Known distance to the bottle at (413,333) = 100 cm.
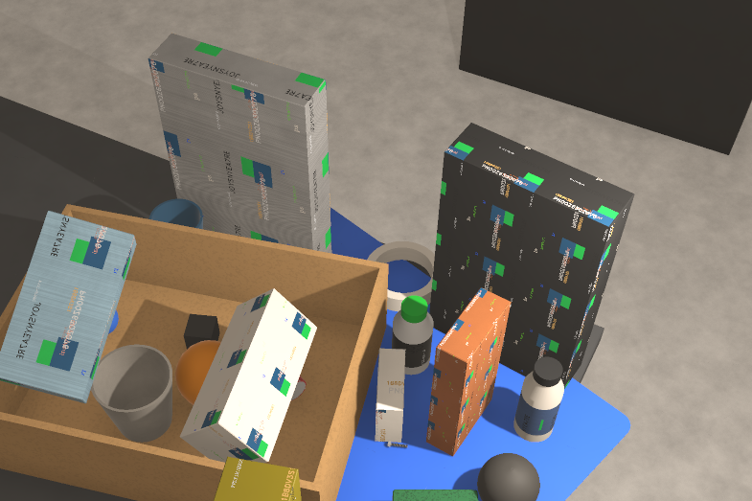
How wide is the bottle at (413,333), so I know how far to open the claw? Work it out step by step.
Distance ≈ 100.0 cm (from the question)
Edges: (392, 333), (431, 336)
Span in the image = √((431 − 392)² + (336 − 333)²) = 39 px
Focal length ≈ 980 px
Real span = distance × span in the image / focal length = 100.0 × 39 / 980 = 4.0 cm
